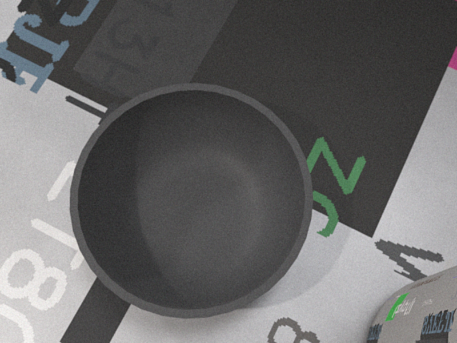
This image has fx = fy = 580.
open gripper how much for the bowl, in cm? 9
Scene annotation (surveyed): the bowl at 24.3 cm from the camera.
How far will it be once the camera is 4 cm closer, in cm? 20.3
